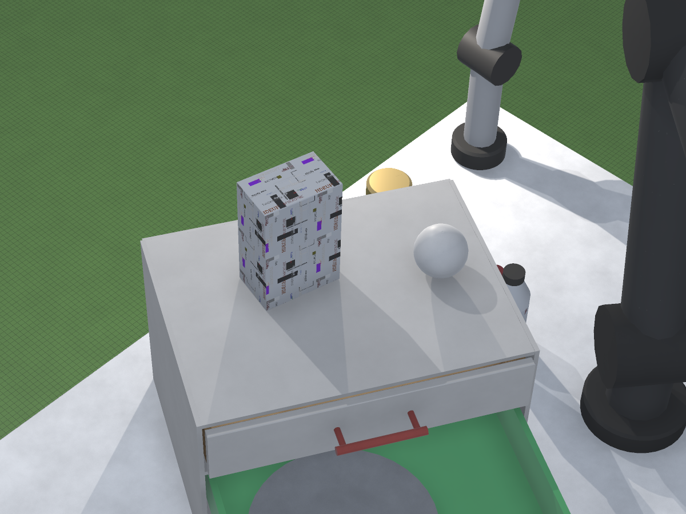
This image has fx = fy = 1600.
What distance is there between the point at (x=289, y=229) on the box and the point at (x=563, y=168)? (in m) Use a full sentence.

Going straight from the point at (x=289, y=229) on the box to the point at (x=563, y=168) covers 0.78 m.

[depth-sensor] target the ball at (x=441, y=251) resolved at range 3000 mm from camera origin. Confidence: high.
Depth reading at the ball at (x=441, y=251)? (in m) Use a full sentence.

The camera sees the ball at (x=441, y=251) at a depth of 3 m.

